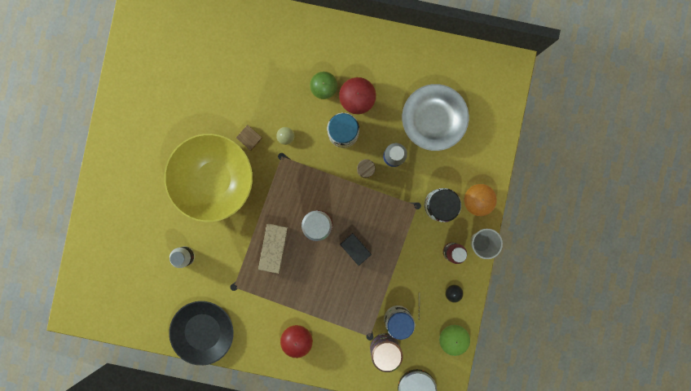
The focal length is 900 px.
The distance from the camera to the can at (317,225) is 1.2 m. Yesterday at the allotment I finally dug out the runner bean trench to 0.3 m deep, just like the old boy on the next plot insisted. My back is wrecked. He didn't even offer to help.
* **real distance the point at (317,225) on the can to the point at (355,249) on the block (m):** 0.1
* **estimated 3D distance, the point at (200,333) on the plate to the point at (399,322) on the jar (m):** 0.3
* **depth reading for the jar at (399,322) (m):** 1.4
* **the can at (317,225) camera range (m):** 1.2
